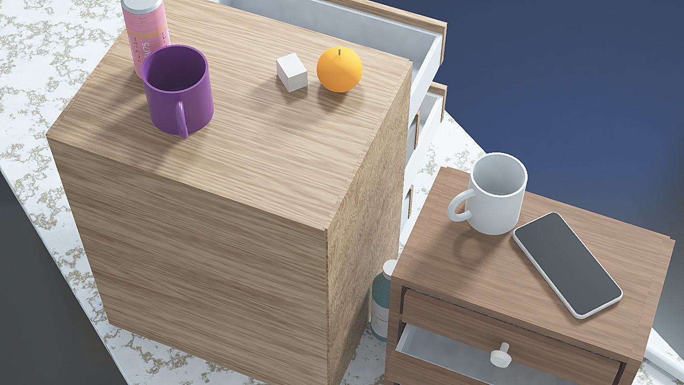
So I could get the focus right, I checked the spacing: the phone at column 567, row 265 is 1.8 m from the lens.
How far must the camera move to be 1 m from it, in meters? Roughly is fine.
0.8 m
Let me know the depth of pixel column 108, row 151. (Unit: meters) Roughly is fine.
1.8 m
